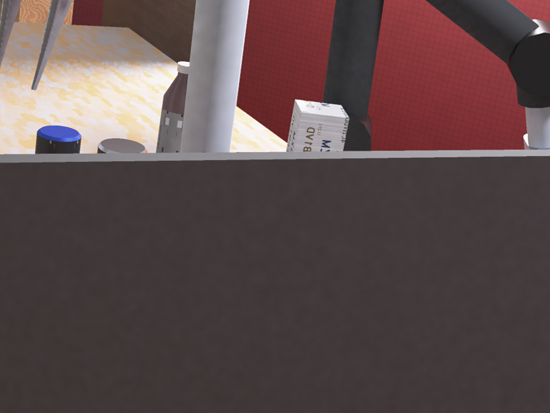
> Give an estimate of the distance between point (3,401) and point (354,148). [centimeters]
My estimate is 88.2 cm.
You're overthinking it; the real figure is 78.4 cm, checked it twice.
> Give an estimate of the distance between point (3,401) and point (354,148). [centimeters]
I get 78.4 cm.
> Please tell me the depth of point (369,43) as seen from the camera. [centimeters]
The depth is 152.5 cm.
